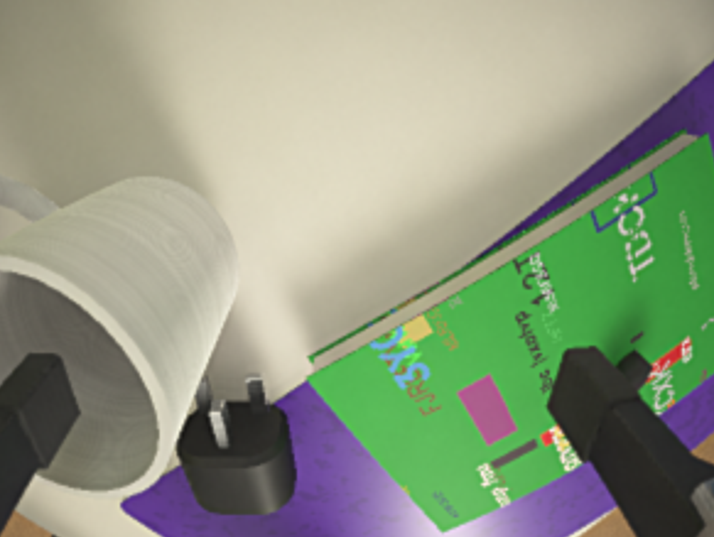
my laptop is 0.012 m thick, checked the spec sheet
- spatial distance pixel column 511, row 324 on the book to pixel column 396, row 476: 0.083 m.
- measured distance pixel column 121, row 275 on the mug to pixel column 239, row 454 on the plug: 0.089 m.
